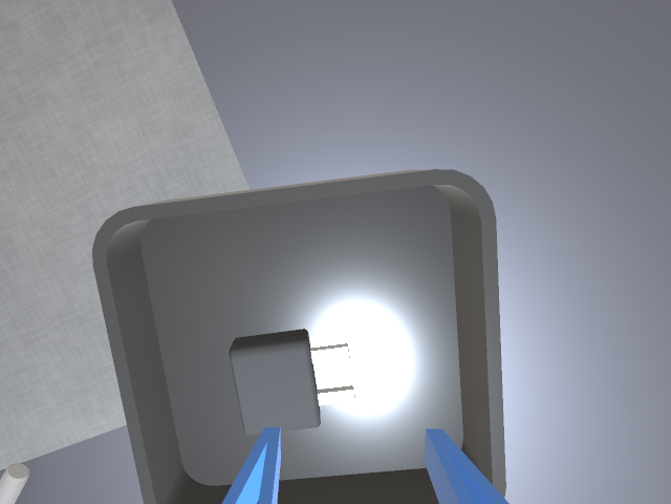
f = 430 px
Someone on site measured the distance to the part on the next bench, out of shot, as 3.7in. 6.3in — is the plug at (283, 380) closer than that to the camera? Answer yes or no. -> no
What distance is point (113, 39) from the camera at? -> The camera depth at point (113, 39) is 7.3in.
